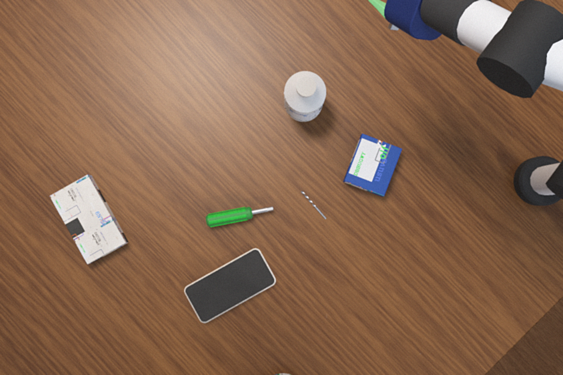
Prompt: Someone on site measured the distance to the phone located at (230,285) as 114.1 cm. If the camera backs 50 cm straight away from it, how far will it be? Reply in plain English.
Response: It works out to 164.1 cm.

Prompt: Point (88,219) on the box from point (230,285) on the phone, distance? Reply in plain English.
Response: Going straight from point (88,219) on the box to point (230,285) on the phone covers 26 cm.

